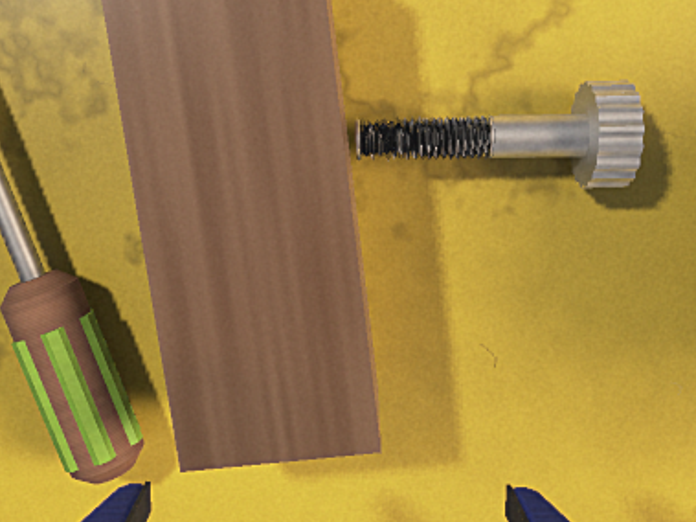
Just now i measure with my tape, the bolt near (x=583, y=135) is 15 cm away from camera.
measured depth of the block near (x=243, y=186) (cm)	13.4
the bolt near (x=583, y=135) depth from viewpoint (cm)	15
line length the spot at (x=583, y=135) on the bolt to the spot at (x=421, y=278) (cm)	4.8
